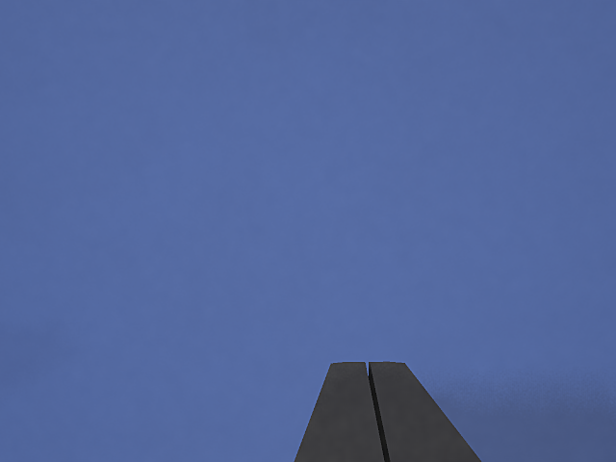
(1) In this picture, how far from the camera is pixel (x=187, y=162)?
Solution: Roughly 17.1 cm
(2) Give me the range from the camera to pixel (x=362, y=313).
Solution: Roughly 18.9 cm
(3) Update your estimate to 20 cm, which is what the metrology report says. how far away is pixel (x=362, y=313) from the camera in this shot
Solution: 20 cm
